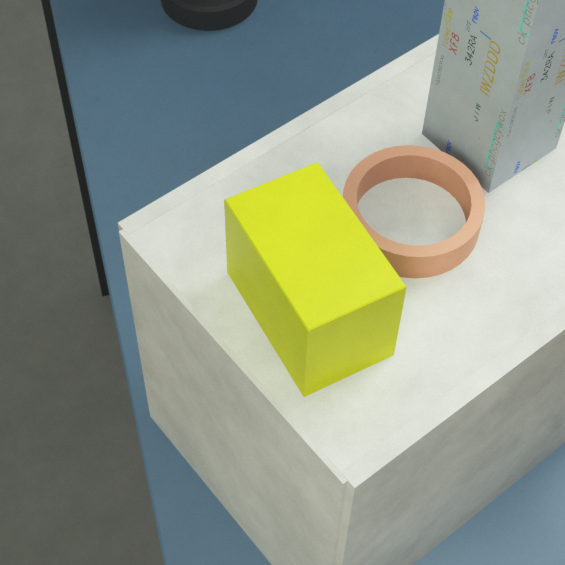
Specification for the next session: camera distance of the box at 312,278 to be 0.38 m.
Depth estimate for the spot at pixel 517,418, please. 0.812 m
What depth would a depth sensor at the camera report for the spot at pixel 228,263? 0.739 m
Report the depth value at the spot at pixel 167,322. 0.791 m
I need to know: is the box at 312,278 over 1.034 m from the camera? No
